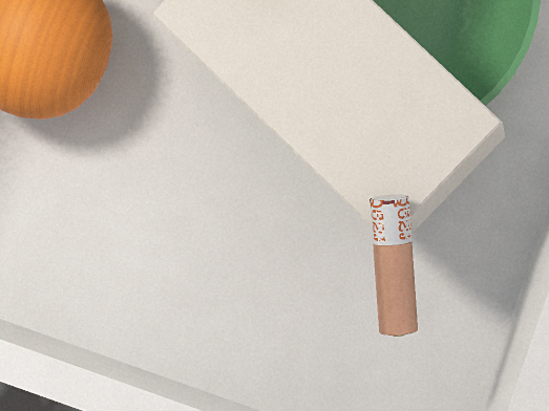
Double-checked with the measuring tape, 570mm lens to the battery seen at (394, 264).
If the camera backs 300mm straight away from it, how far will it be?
That would be 870mm.
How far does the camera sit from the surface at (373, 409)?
The depth is 649mm.
